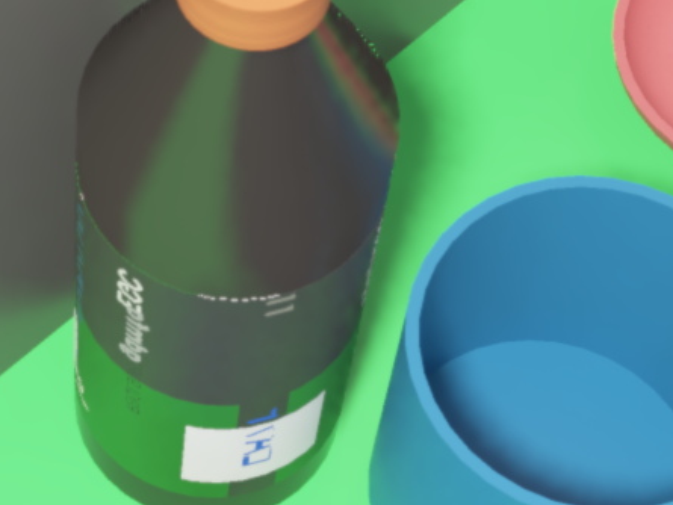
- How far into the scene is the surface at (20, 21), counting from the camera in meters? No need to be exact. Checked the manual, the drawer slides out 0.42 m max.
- 0.52 m.
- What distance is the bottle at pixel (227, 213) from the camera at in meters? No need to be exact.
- 0.51 m.
